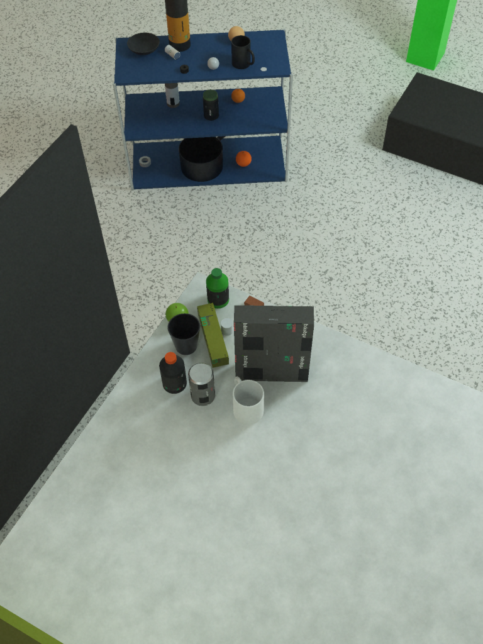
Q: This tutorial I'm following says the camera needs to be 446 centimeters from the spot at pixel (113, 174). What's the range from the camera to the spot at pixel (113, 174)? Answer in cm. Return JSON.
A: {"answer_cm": 367}
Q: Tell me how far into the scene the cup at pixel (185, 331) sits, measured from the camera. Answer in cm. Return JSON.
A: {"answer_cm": 225}
